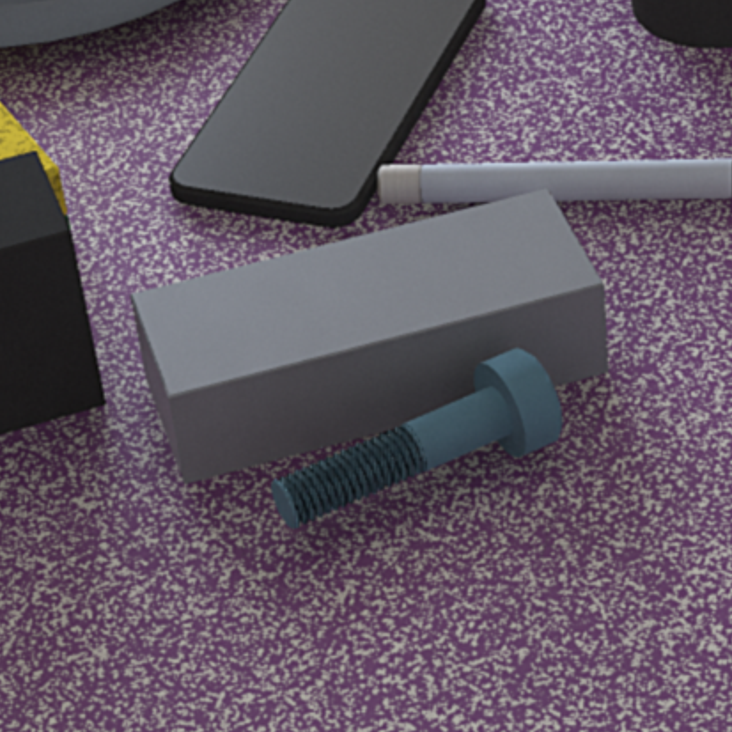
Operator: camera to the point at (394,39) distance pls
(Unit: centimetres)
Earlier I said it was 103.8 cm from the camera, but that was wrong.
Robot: 103
